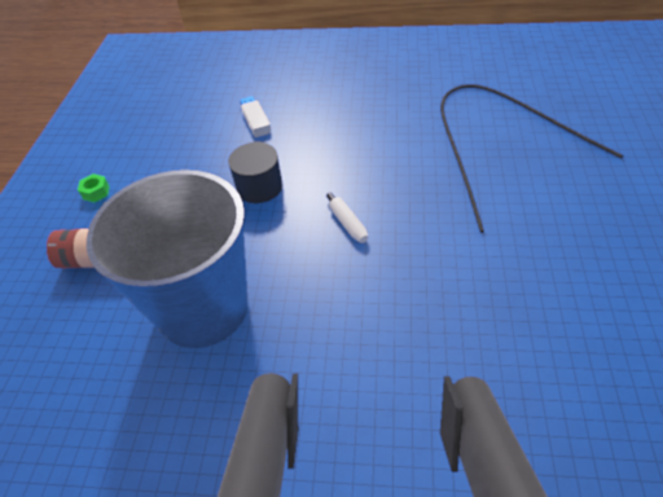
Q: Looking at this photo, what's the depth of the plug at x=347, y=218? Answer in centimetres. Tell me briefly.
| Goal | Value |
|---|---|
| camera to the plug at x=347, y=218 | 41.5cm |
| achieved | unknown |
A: About 37.3cm.
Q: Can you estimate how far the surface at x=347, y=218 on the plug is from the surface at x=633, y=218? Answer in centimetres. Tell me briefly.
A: Close to 19.3cm.
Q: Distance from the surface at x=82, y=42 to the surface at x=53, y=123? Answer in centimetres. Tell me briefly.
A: Around 190.5cm, point to point.
